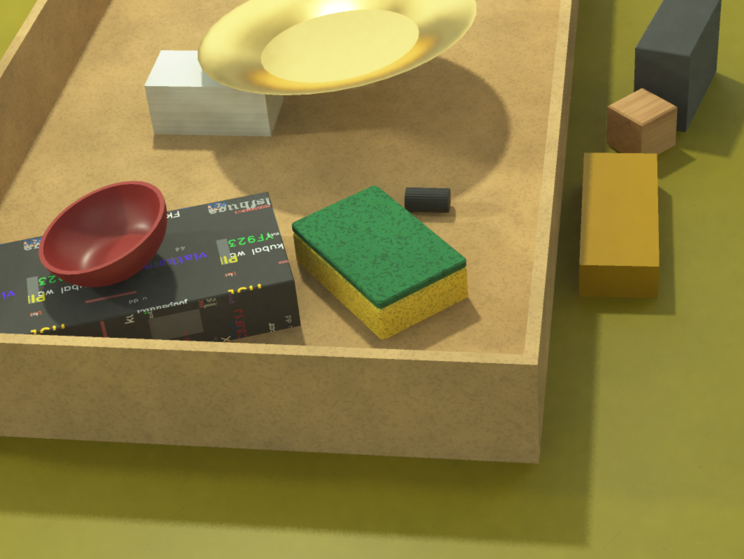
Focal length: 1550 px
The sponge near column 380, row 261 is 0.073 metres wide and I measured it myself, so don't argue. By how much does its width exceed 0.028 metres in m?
0.045
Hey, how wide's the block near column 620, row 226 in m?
0.049
